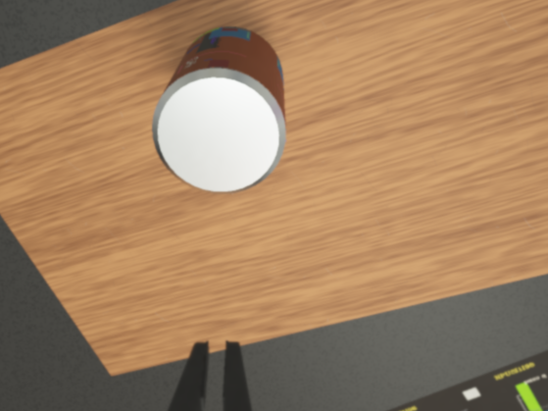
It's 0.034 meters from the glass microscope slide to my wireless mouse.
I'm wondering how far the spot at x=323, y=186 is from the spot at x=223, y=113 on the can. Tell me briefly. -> Close to 0.164 meters.
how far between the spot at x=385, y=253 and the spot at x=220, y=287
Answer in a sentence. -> I get 0.15 meters.
